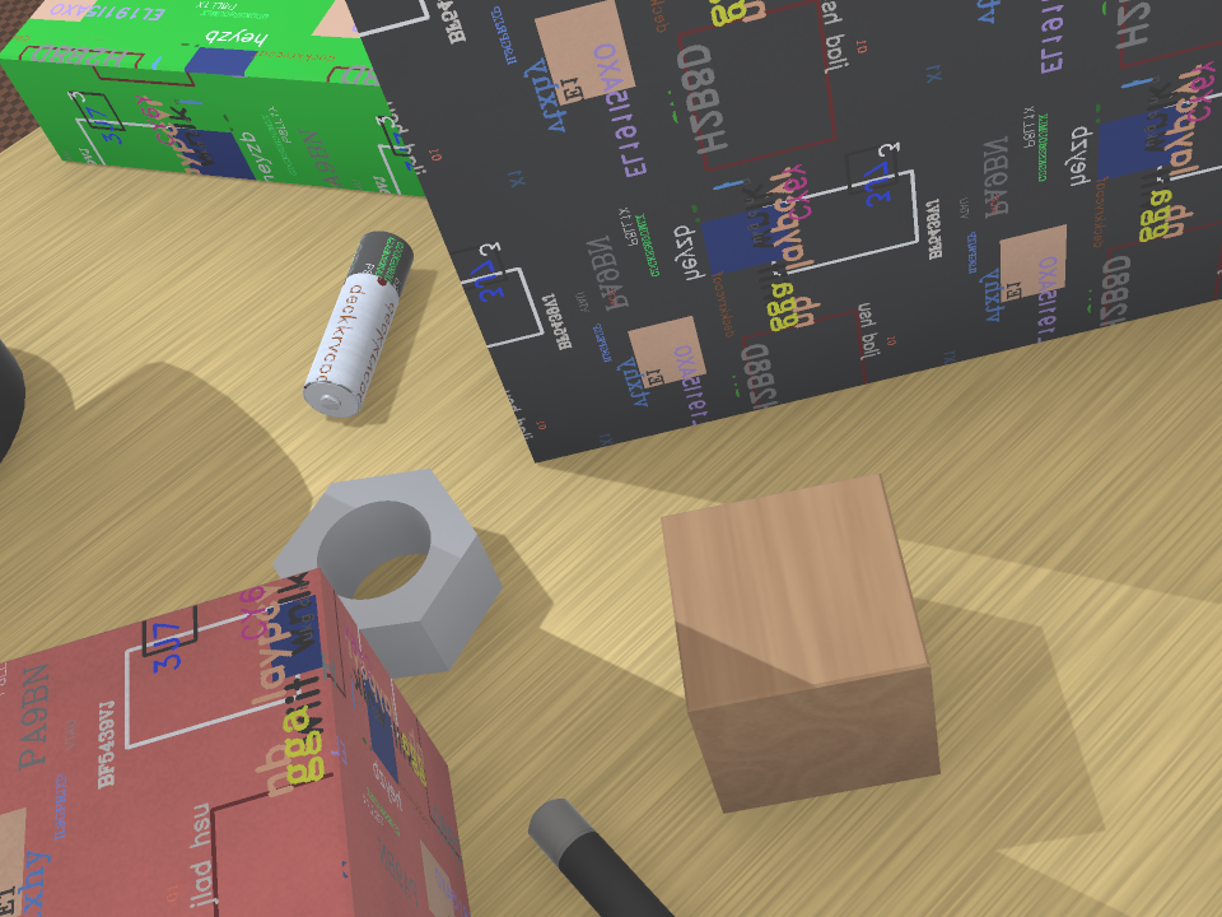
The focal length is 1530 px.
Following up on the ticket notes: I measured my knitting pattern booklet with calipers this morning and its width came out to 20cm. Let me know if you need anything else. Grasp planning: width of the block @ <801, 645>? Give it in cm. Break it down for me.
Distance from the camera ~ 25.9 cm
Endpoints: (681, 669), (918, 621)
Span in pixels = sqrt((918 - 681)**2 + (669 - 621)**2) = 242 px
Actual span = distance from the camera * span in pixels / focal length = 25.9 * 242 / 1530 = 4.1 cm
